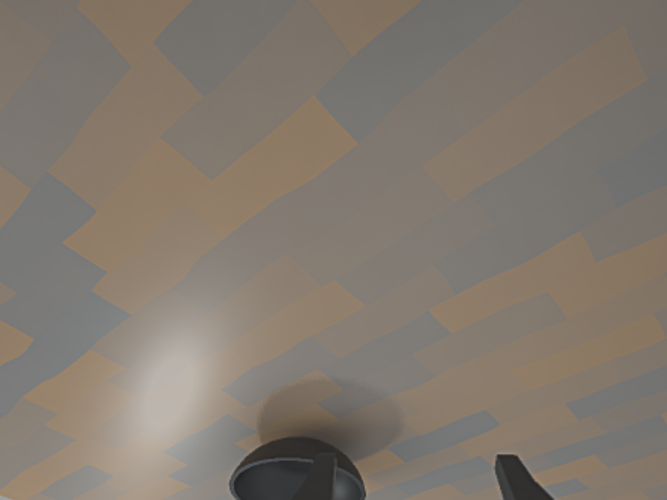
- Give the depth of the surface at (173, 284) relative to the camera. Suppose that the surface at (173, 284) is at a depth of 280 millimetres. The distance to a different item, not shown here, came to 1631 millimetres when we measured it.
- 280 millimetres
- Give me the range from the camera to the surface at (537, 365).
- 301 millimetres
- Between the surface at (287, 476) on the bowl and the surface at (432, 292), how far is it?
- 235 millimetres
